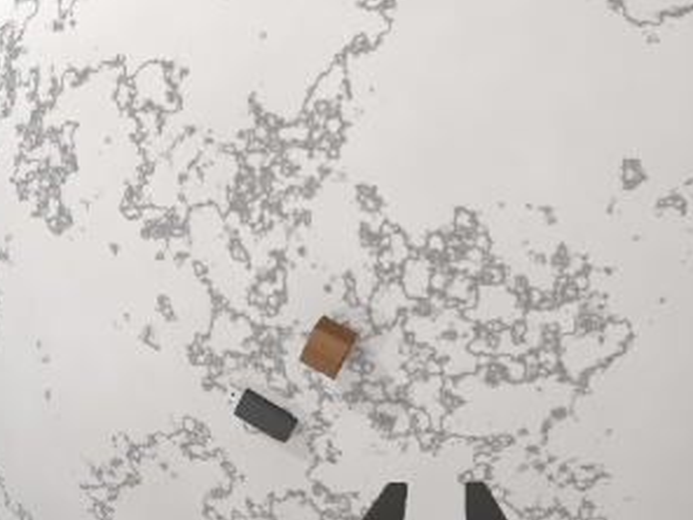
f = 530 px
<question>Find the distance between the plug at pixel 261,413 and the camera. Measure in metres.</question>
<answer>0.277 m</answer>
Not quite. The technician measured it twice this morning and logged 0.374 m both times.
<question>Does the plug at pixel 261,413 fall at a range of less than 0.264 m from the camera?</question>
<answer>No</answer>
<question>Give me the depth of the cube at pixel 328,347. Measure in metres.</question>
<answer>0.333 m</answer>
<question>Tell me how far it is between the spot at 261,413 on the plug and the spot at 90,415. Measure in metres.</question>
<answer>0.183 m</answer>
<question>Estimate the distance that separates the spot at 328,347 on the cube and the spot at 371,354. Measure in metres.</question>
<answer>0.038 m</answer>
